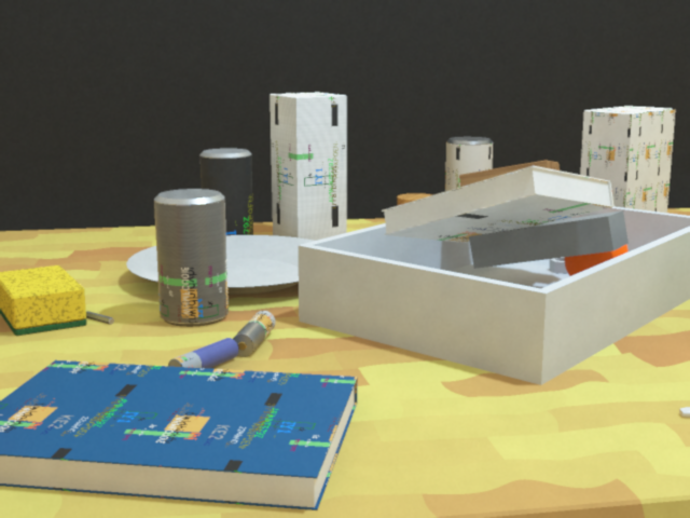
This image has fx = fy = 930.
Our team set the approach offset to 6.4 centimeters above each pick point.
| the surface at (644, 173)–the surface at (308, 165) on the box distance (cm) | 40.4 |
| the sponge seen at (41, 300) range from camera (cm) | 85.2 |
